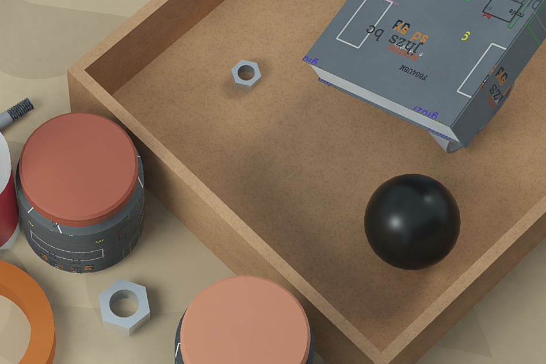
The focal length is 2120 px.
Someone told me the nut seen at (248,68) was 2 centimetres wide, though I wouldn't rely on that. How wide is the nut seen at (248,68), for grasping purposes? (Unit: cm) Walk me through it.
Distance from the camera ≈ 152.3 cm
Opposite edges: (231, 72), (260, 78)
Apparent span = √((260 − 231)² + (78 − 72)²) = 30 px
Real span = distance from the camera × apparent span ÷ focal length = 152.3 × 30 ÷ 2120 = 2.2 cm
